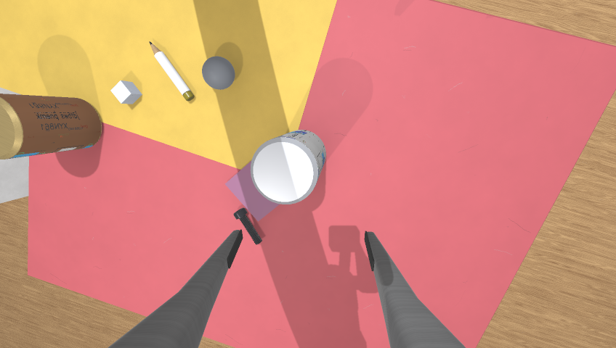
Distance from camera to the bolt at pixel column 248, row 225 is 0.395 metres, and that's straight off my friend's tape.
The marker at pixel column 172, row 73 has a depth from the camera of 0.36 metres.
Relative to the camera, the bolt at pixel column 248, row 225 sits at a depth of 0.395 metres.
